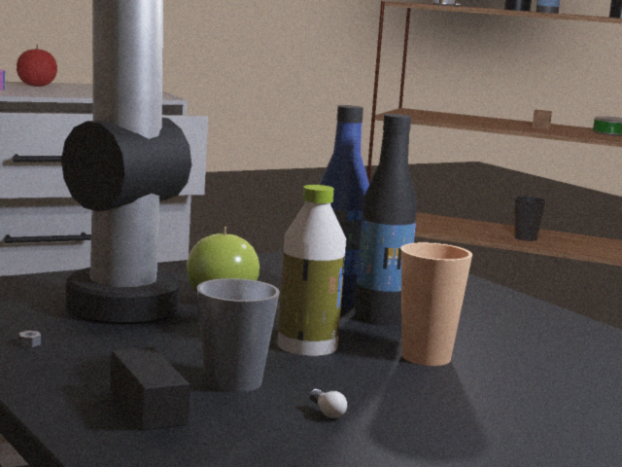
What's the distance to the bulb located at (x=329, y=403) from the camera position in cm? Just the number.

94.1

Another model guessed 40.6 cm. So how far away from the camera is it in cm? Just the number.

94.1

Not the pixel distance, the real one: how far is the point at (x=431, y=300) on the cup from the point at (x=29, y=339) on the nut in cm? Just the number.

39.6

